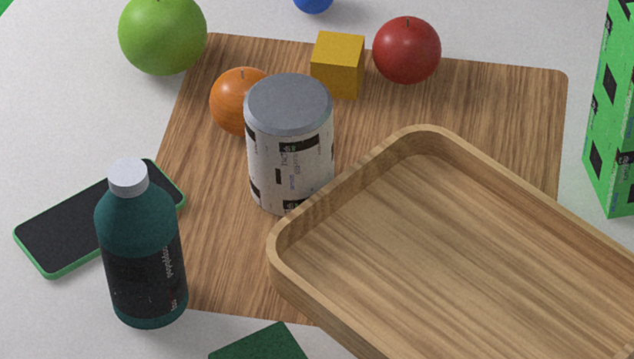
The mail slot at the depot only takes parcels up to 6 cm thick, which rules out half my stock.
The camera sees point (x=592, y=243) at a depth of 116 cm.
